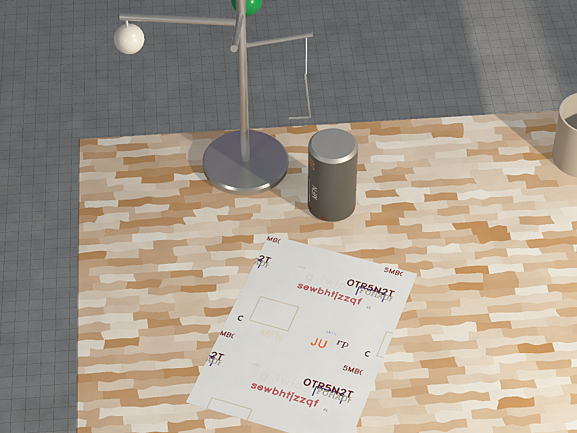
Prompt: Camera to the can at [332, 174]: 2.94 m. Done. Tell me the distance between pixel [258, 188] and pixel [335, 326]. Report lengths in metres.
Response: 0.36 m.

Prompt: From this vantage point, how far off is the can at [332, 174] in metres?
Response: 2.94 m.

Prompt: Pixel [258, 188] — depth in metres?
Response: 3.08 m.

